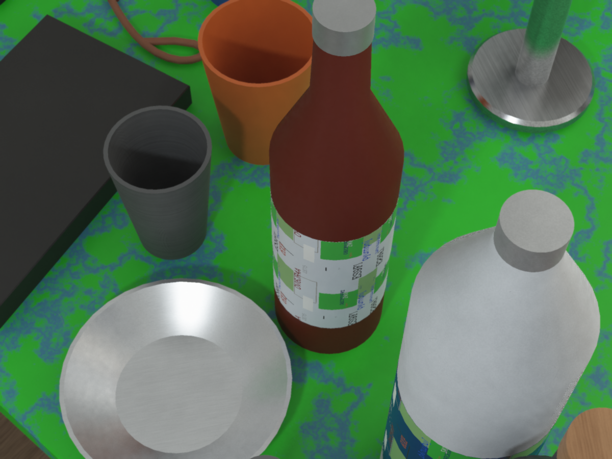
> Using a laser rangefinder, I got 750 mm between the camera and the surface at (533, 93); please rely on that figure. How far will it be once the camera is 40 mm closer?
710 mm
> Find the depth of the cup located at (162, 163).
680 mm
